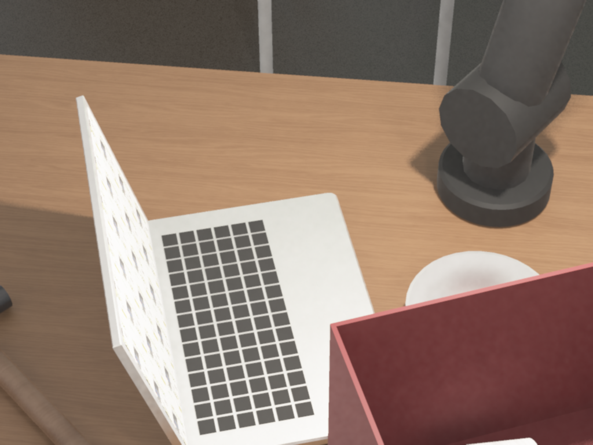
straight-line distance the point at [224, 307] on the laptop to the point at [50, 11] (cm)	193.5
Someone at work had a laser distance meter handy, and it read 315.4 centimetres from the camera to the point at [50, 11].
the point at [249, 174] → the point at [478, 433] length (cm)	42.6
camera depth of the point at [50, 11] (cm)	315.4
